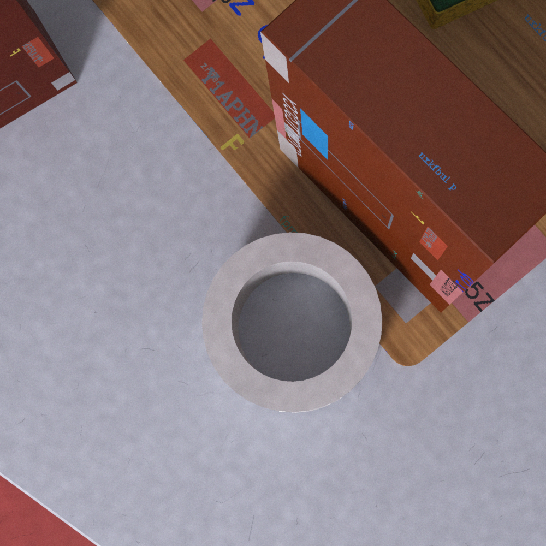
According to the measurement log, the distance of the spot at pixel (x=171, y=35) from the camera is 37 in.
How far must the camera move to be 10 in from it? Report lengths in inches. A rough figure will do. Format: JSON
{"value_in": 27}

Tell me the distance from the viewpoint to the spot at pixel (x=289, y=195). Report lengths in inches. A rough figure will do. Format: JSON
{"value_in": 36}

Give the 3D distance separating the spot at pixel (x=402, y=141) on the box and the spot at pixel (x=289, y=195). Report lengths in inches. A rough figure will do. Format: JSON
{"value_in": 12}

